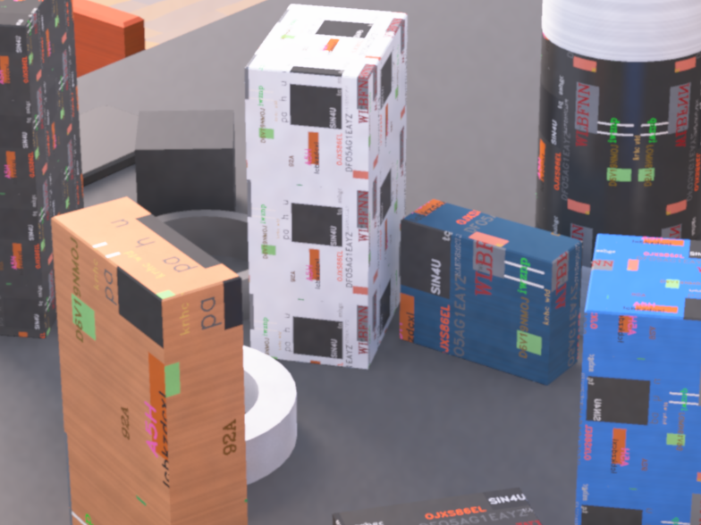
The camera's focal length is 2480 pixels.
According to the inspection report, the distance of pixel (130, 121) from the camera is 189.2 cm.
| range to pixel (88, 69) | 333 cm |
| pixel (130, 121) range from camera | 189.2 cm |
